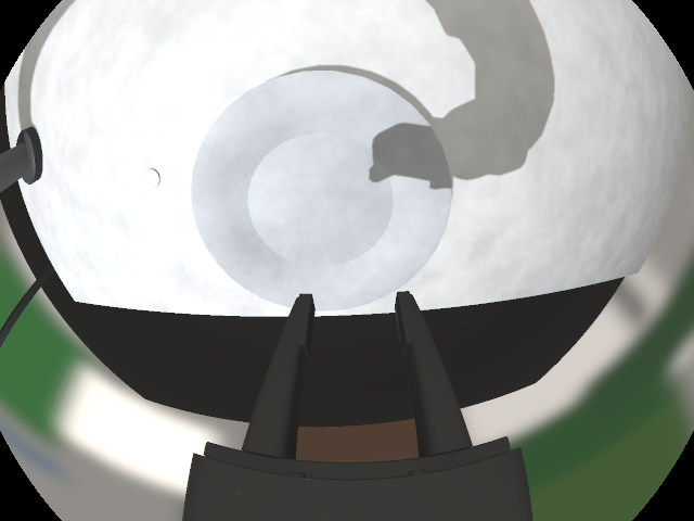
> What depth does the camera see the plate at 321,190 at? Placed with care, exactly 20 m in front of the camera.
It looks closer to 20.1 centimetres, so I'd double-check that 20 m.
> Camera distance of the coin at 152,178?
17.5 centimetres.
